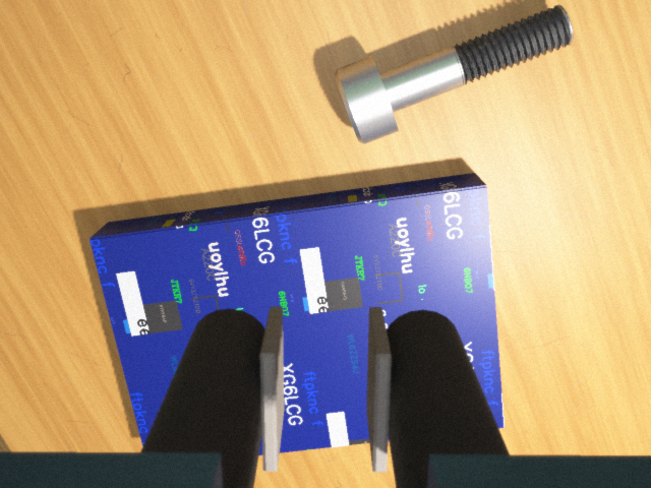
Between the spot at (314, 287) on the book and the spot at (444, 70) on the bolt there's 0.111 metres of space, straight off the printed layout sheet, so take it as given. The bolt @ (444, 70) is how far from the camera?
The depth of the bolt @ (444, 70) is 0.288 metres.
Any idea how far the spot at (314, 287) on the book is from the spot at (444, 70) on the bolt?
Measured point to point, the spot at (314, 287) on the book and the spot at (444, 70) on the bolt are 0.111 metres apart.
